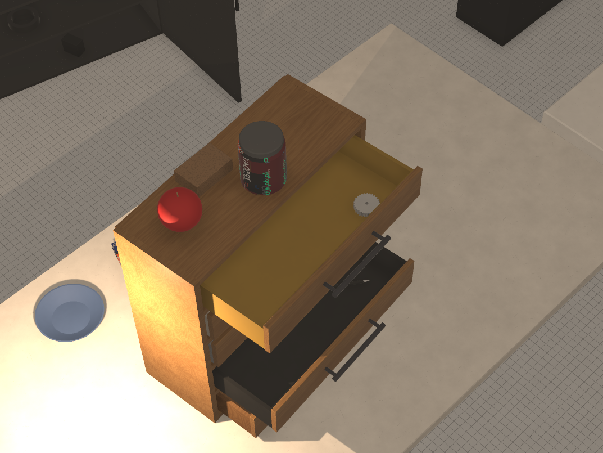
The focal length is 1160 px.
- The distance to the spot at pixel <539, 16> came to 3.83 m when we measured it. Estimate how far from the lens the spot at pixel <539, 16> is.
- The camera is 3.83 m from the spot at pixel <539, 16>.
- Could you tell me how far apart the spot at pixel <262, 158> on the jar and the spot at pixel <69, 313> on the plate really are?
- It comes to 0.73 m.
